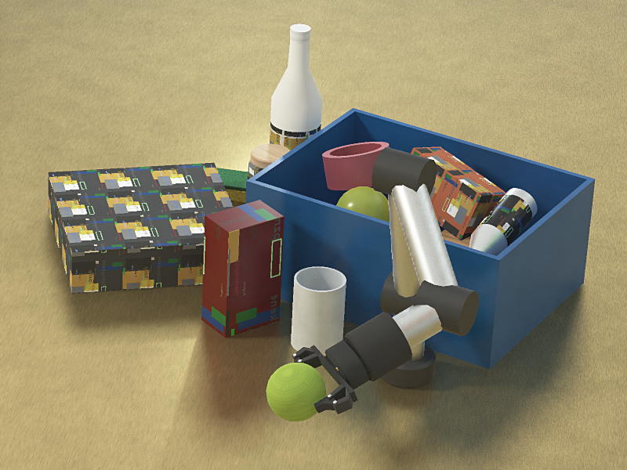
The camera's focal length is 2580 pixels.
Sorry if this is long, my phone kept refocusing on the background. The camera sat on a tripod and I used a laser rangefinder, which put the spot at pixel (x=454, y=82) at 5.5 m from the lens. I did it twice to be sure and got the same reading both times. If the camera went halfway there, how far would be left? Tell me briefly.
That would be 2.75 m.
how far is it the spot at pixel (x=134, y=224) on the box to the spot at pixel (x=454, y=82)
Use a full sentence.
The segment joining the spot at pixel (x=134, y=224) on the box and the spot at pixel (x=454, y=82) has a length of 1.08 m.
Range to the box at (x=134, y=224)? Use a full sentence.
The camera sees the box at (x=134, y=224) at a depth of 4.68 m.
